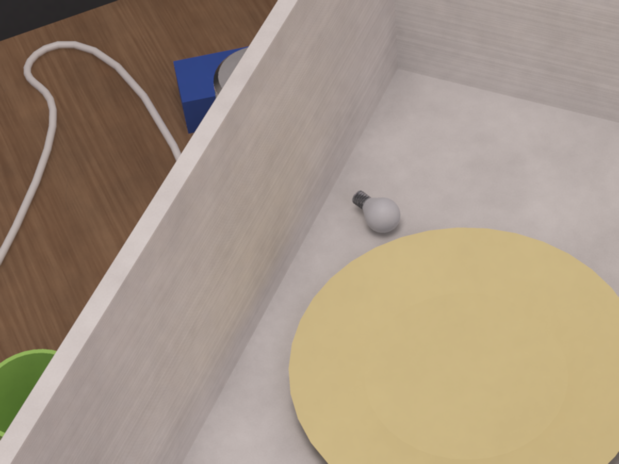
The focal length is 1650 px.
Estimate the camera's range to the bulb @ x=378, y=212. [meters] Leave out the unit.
1.233
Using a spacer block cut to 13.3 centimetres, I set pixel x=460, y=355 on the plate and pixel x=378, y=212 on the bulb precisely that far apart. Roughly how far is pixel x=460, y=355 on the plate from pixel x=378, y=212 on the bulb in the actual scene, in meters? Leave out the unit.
0.133
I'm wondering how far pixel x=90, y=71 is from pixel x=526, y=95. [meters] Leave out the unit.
0.367
